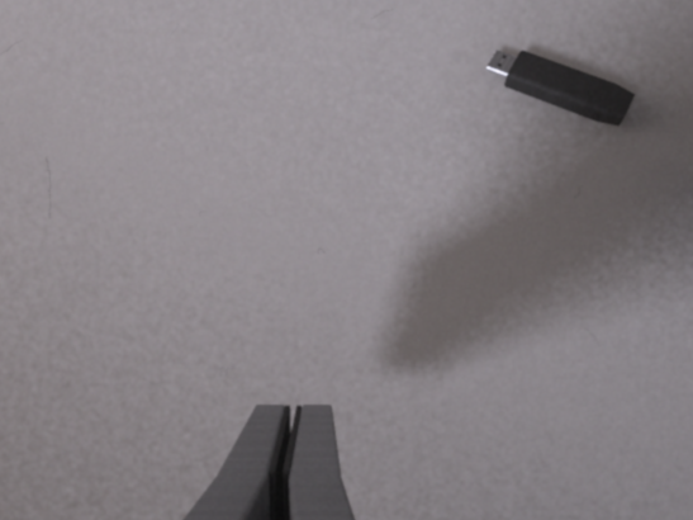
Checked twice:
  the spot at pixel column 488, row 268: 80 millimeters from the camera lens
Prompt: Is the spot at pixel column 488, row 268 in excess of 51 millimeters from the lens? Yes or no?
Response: yes

